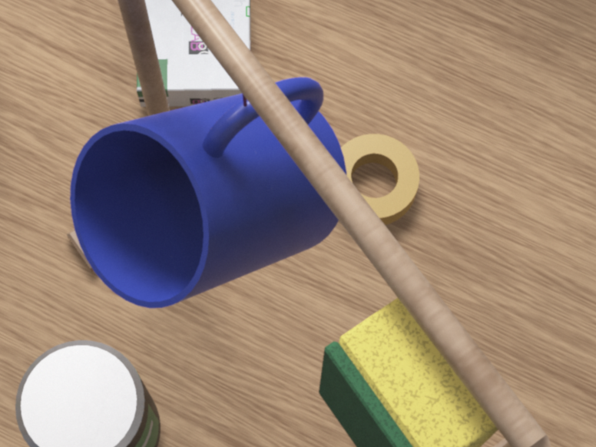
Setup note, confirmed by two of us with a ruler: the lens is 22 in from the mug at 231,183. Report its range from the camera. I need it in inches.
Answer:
22 in.
